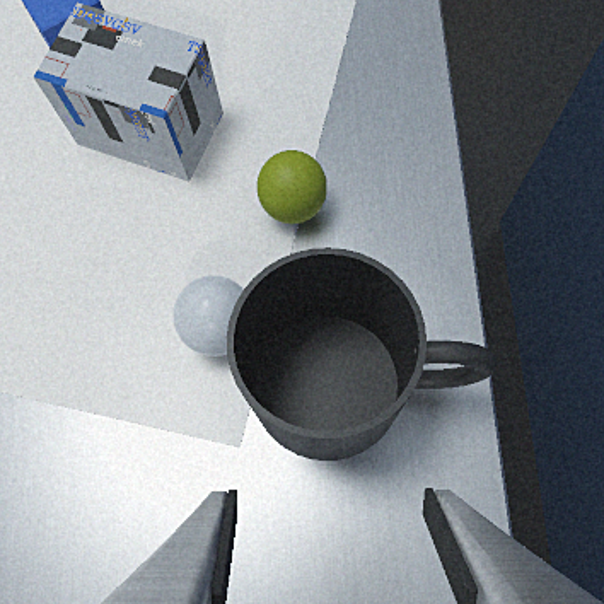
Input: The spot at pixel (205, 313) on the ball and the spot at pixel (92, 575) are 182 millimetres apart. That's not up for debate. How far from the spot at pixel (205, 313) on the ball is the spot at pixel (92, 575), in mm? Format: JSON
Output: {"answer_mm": 182}
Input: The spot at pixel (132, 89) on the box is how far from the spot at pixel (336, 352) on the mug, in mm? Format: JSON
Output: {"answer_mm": 216}
